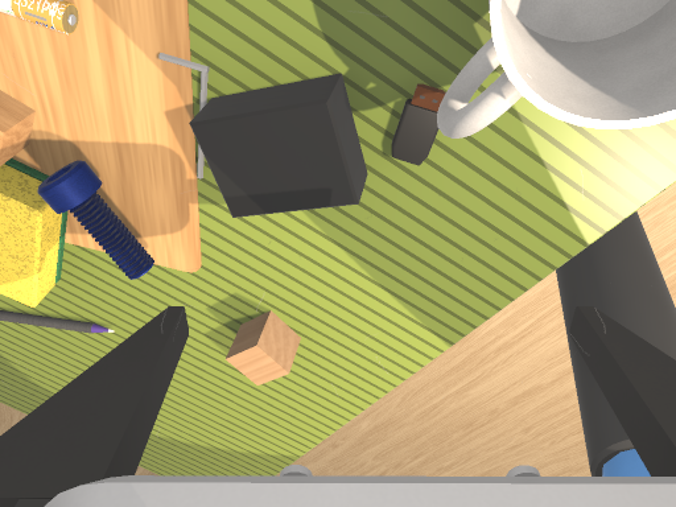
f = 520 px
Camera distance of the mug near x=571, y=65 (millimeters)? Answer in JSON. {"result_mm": 194}
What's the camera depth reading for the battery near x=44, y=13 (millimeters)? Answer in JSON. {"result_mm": 240}
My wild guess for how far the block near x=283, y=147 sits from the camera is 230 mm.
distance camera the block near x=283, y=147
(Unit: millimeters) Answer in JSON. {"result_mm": 241}
